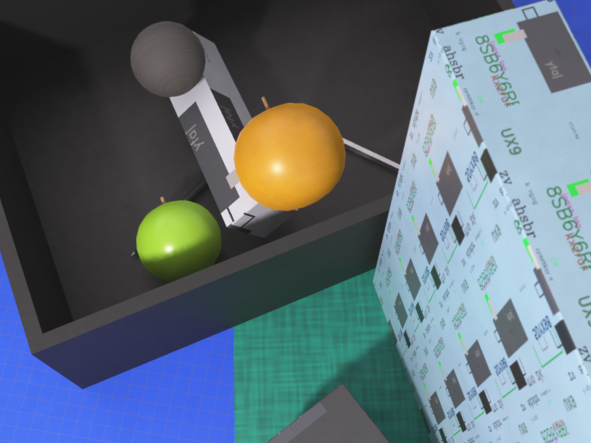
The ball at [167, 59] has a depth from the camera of 59 cm.
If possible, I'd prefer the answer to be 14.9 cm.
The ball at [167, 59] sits 59 cm from the camera.
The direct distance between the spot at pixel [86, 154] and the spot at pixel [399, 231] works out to 31.4 cm.
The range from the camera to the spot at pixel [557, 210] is 29.5 cm.
